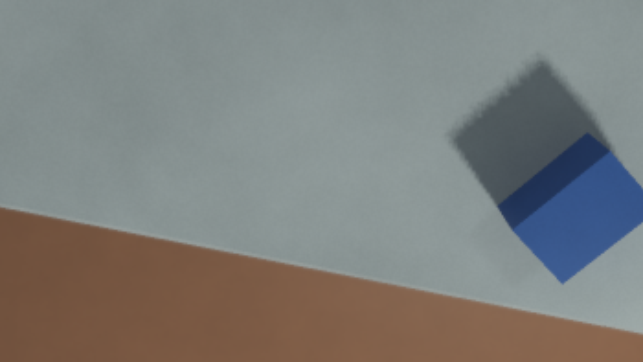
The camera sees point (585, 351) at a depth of 1178 mm.
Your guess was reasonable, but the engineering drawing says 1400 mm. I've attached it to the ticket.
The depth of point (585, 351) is 1400 mm.
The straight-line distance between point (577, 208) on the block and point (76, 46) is 156 mm.
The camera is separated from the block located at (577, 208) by 238 mm.
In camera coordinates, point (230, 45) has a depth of 238 mm.
